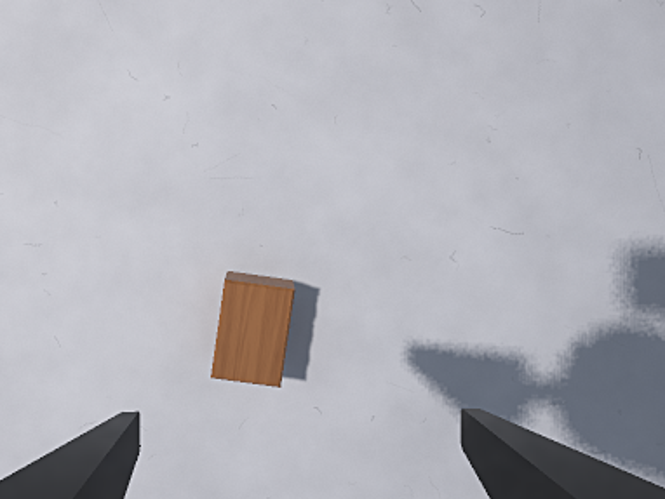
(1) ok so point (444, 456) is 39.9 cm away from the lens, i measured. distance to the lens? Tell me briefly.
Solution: That's 39.9 cm.
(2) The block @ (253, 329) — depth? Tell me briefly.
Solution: It's 34.1 cm away.
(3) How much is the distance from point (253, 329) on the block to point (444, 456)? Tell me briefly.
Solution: It comes to 15.4 cm.
